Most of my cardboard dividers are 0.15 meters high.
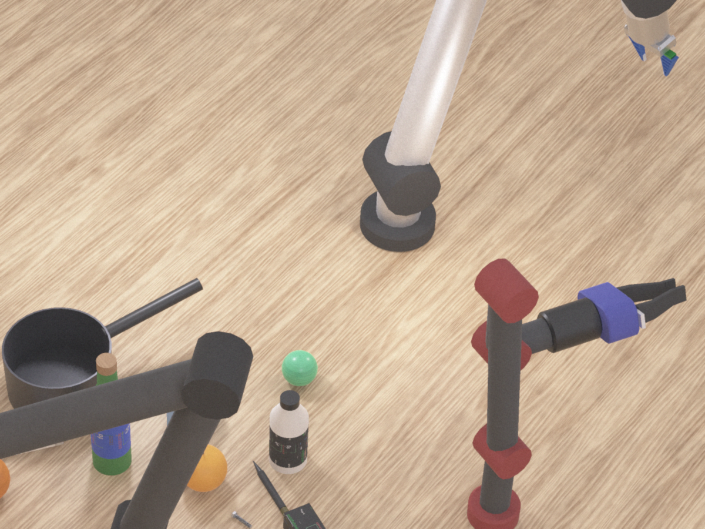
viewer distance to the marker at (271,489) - 3.44 meters
